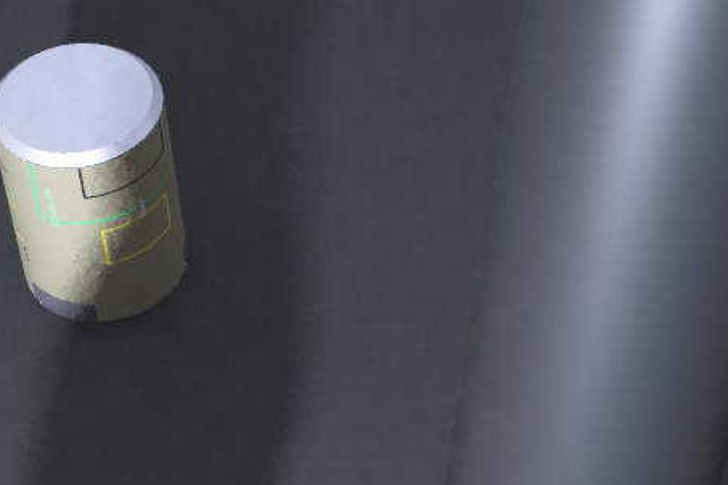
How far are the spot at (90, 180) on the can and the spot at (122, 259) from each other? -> It's about 5.4 cm.
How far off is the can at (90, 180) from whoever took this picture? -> The camera is 110.8 cm from the can at (90, 180).
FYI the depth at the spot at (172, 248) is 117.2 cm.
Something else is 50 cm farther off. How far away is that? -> Going by the figure you gave, it's 167.2 cm.
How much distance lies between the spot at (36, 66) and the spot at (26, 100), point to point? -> Straight line: 2 cm.
